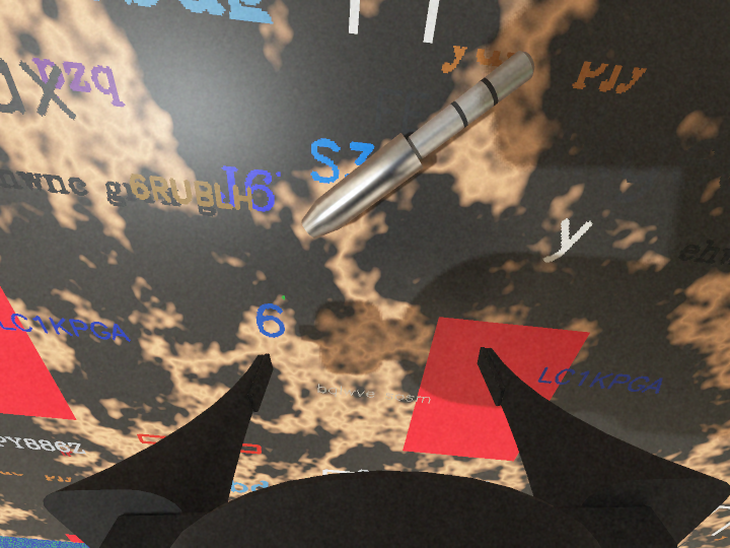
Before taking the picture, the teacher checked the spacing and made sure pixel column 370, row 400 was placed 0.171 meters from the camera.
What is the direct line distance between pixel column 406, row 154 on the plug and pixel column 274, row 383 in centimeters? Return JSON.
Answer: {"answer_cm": 13.9}
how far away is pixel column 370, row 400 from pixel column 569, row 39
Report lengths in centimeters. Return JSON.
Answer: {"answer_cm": 17.6}
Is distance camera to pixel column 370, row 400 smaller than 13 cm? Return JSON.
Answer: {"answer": false}
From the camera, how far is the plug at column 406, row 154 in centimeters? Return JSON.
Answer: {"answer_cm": 9.5}
